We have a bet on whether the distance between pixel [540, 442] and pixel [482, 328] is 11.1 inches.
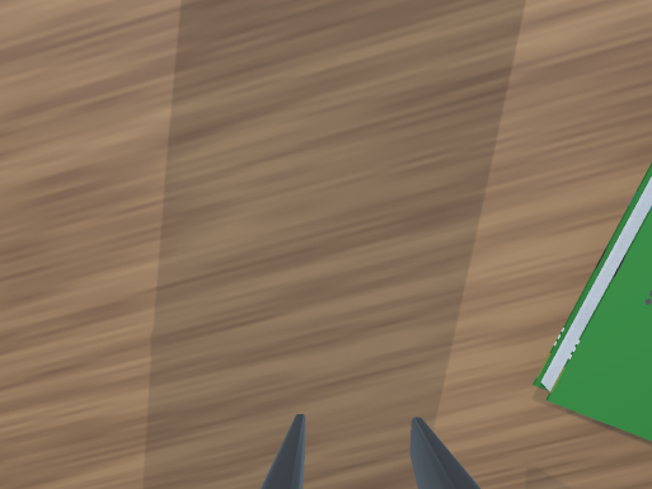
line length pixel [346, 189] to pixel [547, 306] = 2.9 inches
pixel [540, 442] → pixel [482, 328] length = 1.8 inches
